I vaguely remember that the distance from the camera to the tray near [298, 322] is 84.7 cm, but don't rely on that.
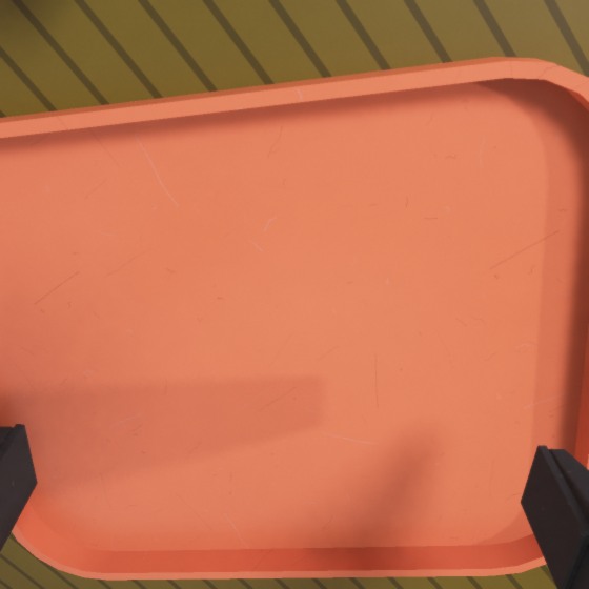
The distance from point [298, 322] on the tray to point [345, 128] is 4.8 cm.
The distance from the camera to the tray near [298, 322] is 14.2 cm.
